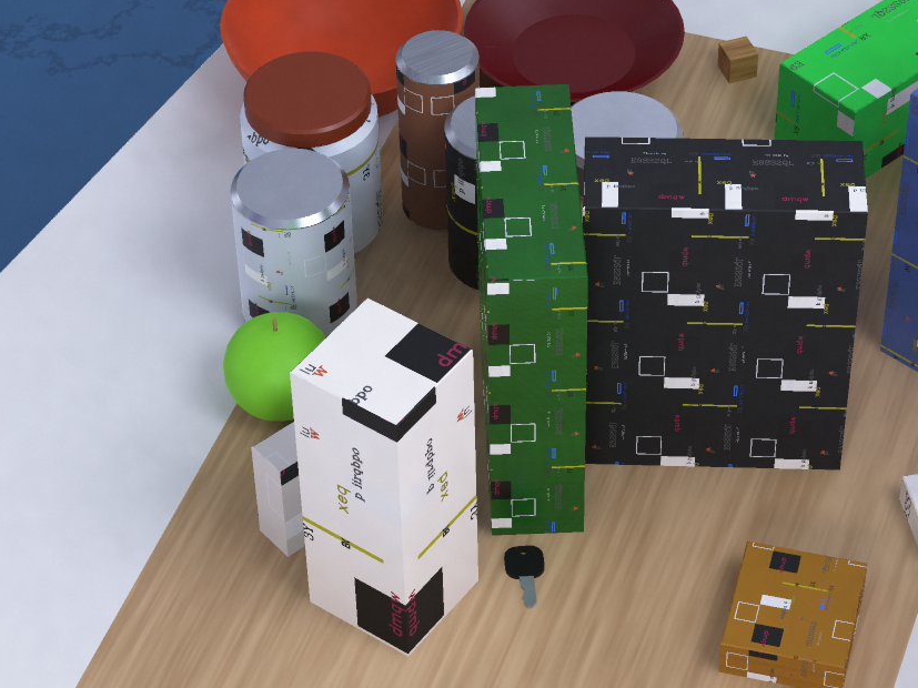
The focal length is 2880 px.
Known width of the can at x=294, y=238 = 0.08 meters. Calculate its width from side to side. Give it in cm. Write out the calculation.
Real span = 8.0 cm, as given
No estimate is needed, so the answer is 8.0 cm.
